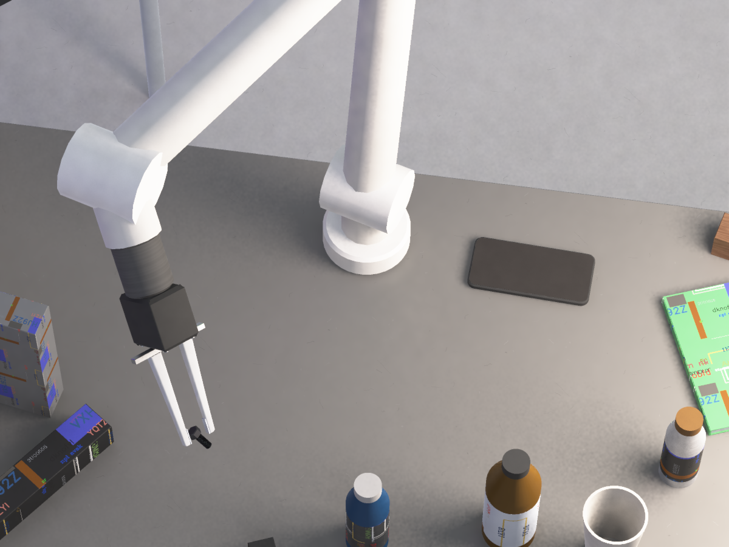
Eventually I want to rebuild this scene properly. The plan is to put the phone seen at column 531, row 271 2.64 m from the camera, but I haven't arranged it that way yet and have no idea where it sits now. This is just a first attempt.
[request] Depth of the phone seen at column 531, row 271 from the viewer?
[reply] roughly 3.27 m
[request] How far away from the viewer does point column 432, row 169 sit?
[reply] roughly 4.32 m
